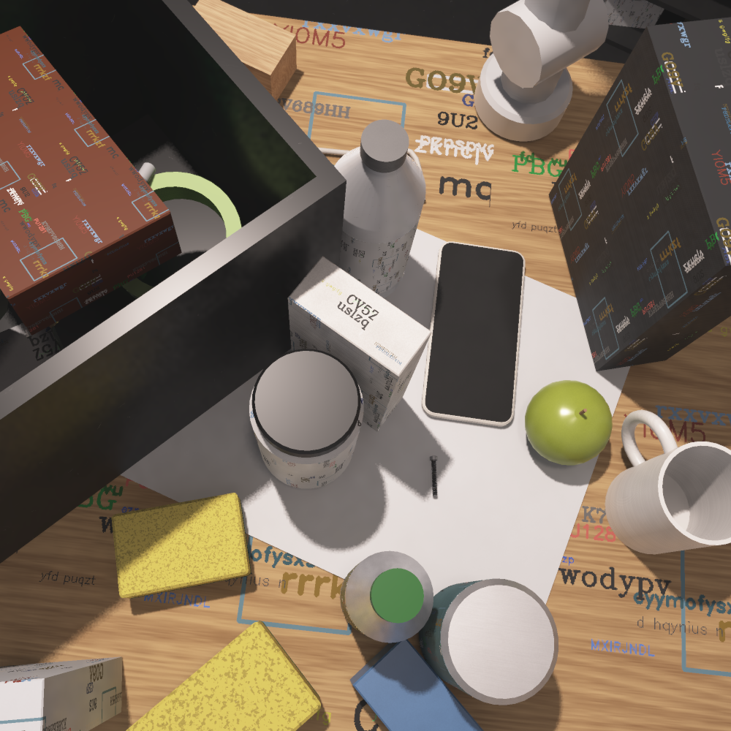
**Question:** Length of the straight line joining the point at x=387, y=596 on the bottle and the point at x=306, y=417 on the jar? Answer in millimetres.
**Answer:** Straight line: 118mm.

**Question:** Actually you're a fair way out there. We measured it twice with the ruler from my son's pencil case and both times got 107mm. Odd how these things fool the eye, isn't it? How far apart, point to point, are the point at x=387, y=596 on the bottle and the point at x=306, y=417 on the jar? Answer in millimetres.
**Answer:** I'll go with the given 107mm.

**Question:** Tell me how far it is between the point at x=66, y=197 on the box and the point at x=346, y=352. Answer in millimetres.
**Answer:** 170mm

